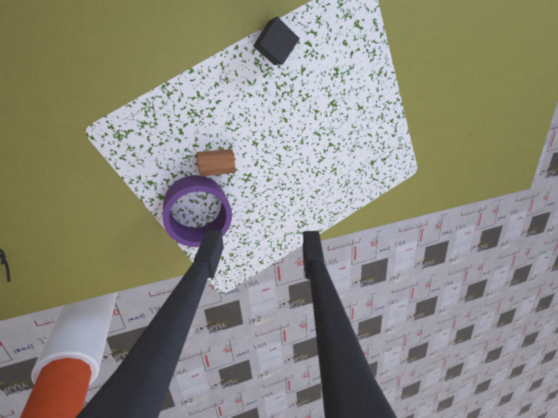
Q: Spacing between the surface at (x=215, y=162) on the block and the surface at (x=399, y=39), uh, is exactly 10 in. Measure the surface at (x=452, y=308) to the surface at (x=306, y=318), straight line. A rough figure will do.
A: 31 in
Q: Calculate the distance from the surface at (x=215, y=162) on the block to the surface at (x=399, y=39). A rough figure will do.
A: 10 in
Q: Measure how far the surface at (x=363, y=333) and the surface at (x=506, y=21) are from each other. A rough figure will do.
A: 47 in
